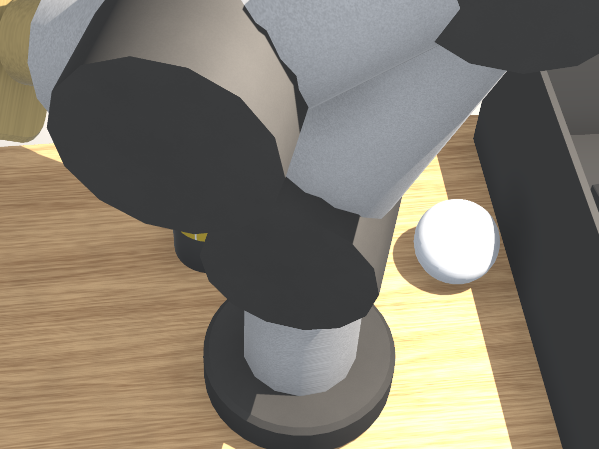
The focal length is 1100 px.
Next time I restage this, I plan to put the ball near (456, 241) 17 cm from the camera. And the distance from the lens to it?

82.8 cm

